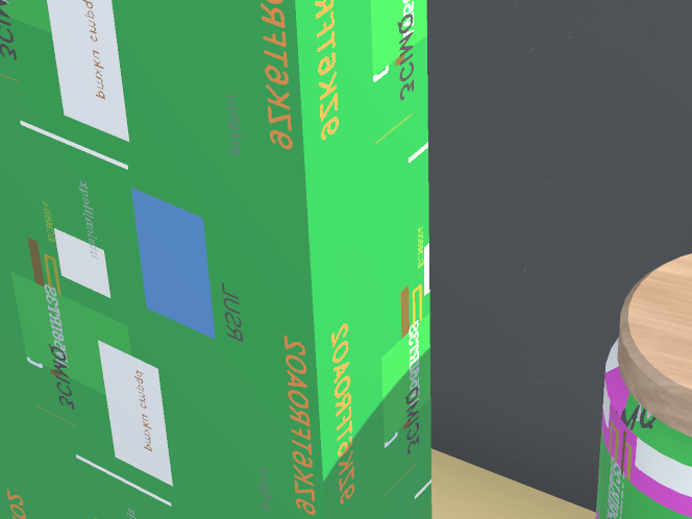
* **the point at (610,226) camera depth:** 0.577 m
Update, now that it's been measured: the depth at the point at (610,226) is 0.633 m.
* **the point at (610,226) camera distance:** 0.633 m
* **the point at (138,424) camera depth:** 0.584 m
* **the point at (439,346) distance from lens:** 0.71 m
